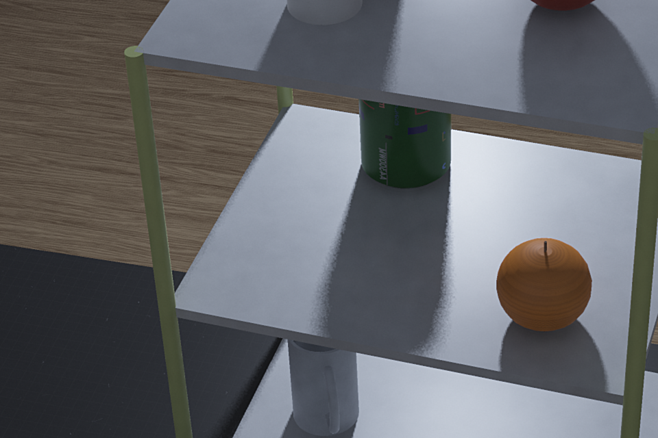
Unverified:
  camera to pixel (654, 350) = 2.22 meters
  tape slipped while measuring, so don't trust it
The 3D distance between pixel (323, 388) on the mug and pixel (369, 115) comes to 0.29 meters.
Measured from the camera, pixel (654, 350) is 2 meters away.
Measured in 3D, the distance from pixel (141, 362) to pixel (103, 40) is 1.81 meters.
